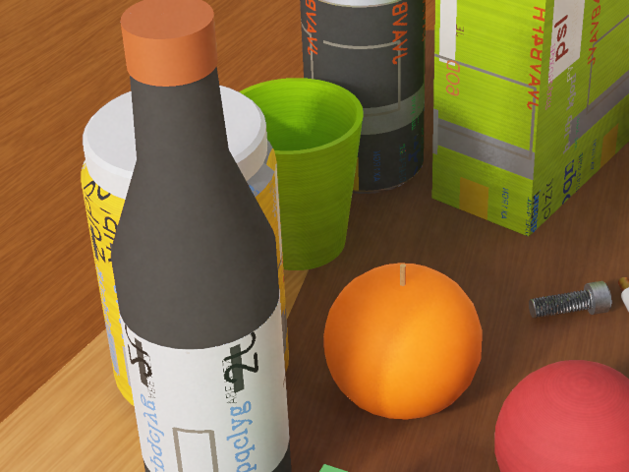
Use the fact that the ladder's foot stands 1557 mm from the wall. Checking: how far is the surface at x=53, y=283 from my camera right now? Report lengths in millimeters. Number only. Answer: 1058
